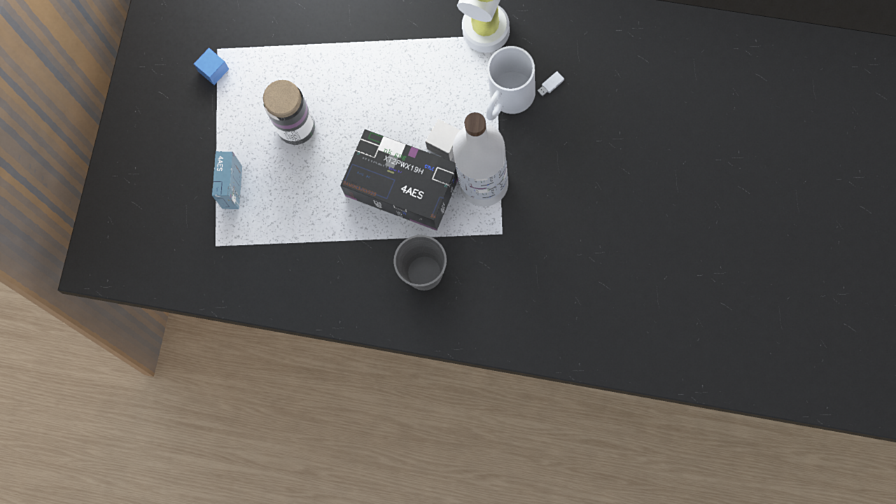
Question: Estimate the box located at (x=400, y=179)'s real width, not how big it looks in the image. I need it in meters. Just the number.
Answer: 0.11

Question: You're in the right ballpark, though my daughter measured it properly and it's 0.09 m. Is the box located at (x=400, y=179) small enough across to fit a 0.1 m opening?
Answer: Yes.

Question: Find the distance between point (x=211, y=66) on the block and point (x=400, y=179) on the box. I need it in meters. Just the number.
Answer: 0.3

